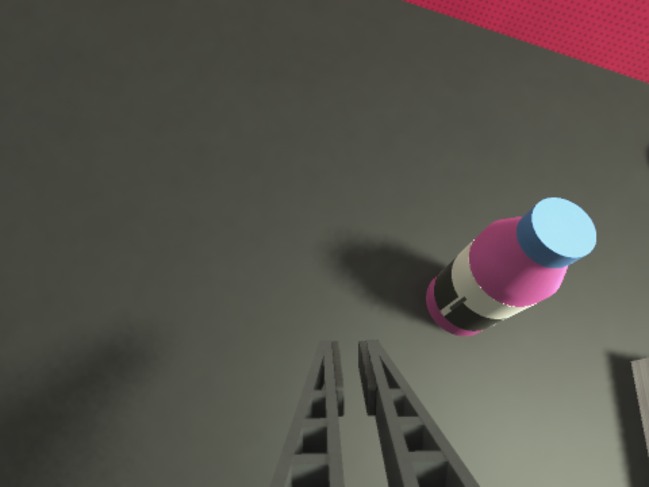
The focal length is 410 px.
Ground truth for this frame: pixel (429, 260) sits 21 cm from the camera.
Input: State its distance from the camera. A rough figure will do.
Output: 21 cm.
